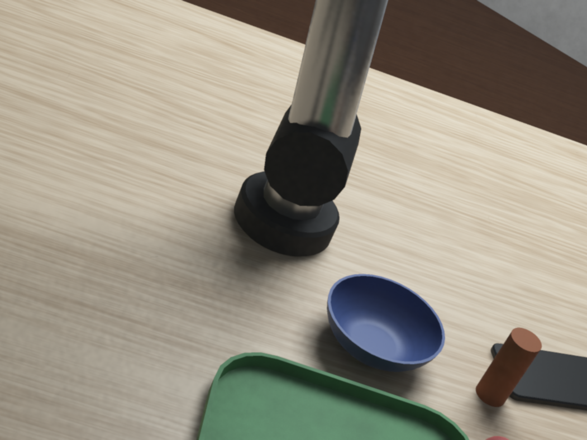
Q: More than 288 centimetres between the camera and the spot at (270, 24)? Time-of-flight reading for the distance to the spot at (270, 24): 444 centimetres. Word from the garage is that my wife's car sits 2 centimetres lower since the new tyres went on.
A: yes
